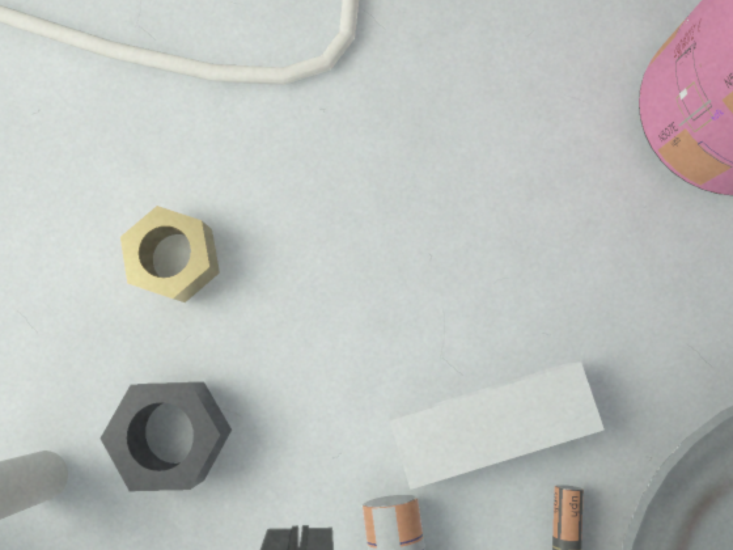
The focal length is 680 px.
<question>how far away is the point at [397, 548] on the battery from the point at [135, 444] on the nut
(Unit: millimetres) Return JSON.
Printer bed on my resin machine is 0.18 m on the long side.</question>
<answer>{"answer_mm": 104}</answer>
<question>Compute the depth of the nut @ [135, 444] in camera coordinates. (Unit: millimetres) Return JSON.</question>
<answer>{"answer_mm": 254}</answer>
